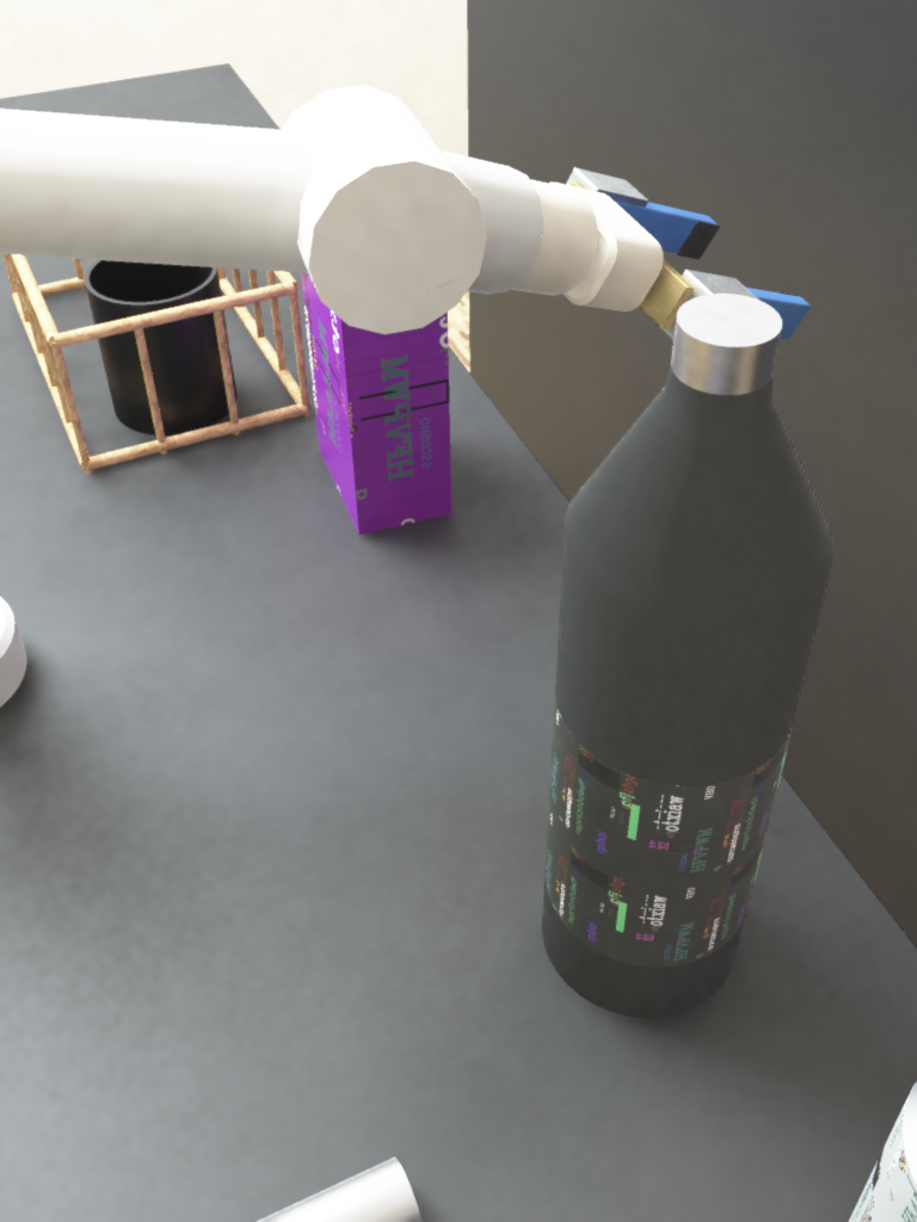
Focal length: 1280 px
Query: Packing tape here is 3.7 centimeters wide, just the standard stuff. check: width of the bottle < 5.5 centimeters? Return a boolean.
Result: False
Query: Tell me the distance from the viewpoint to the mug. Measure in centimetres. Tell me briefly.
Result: Estimated at 82.2 centimeters.
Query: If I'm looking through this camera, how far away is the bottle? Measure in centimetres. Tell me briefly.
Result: It's 40.4 centimeters away.
